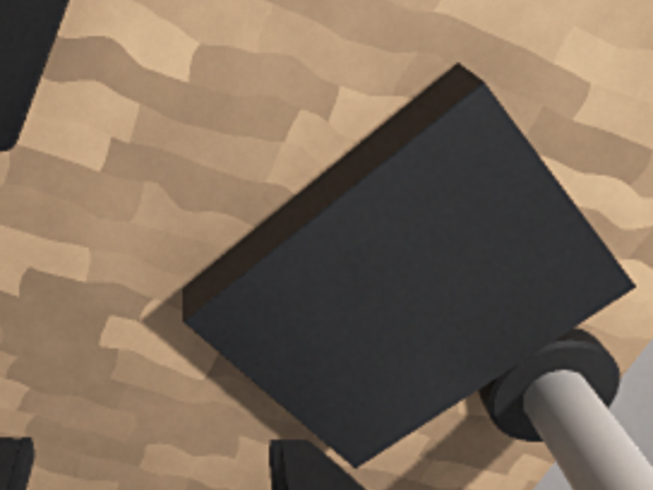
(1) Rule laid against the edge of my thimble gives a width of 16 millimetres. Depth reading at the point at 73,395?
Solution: 477 millimetres
